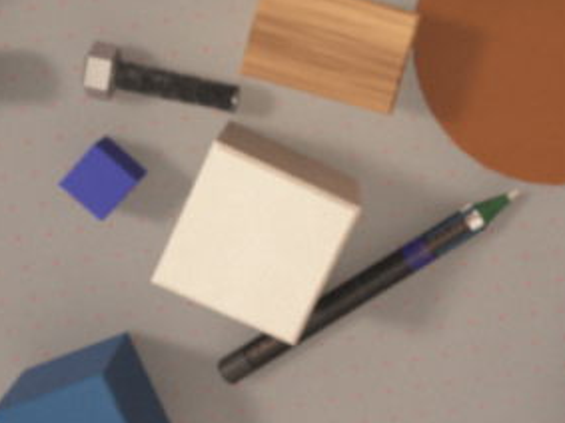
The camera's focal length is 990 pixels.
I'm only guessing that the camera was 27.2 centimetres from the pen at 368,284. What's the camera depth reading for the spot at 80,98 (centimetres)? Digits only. 32.5
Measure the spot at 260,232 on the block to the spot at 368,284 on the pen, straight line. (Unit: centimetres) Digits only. 5.5
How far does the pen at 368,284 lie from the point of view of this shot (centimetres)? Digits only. 32.4
